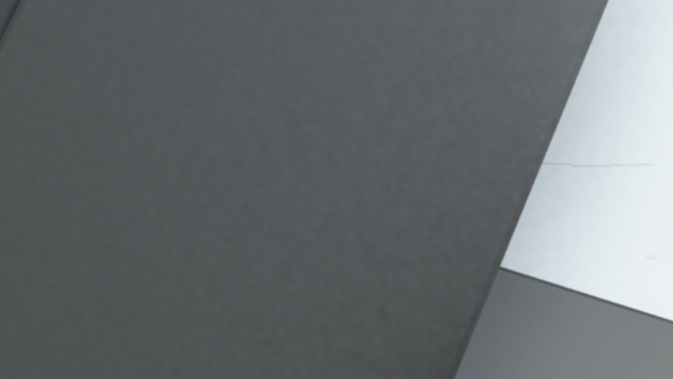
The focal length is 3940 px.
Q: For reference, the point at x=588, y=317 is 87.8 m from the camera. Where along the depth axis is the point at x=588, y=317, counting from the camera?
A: I think there's been a mix-up: it looks like 87.8 centimetres, not 87.8 m.
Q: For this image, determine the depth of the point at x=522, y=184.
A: 73.6 centimetres
